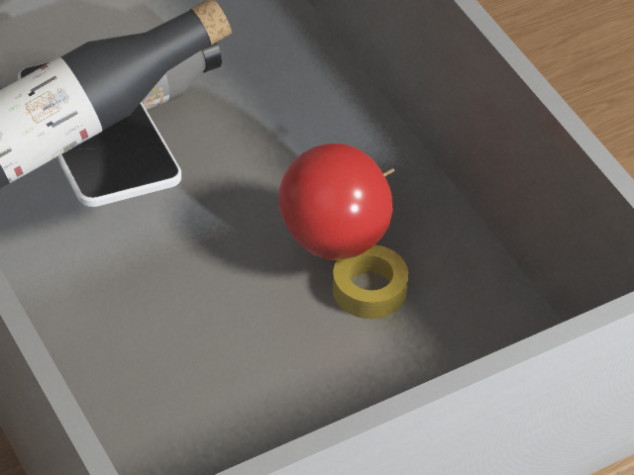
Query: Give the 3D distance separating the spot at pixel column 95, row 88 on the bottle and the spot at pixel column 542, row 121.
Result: 310 millimetres
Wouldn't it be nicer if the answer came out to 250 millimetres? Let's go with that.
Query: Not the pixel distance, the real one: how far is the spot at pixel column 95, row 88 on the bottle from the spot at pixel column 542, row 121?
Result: 310 millimetres
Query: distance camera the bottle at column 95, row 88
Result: 1359 millimetres
